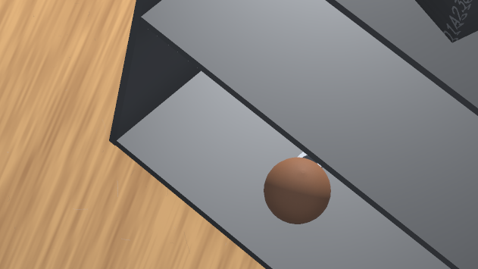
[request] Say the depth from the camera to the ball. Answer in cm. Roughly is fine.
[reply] 156cm.
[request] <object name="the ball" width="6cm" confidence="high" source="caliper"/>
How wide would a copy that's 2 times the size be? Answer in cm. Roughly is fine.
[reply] 12cm.
